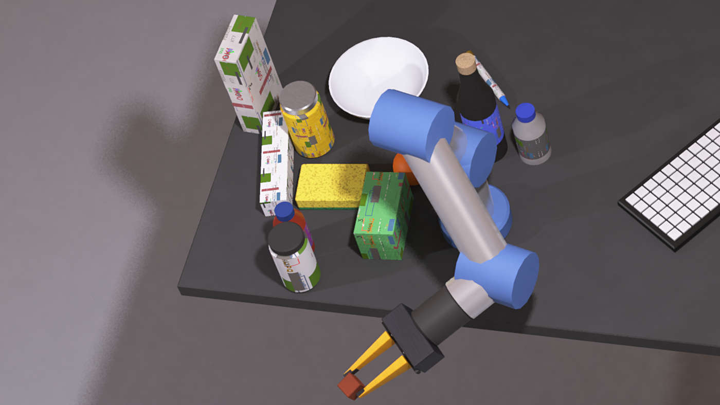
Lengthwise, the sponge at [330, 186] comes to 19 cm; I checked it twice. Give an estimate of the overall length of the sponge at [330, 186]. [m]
0.19
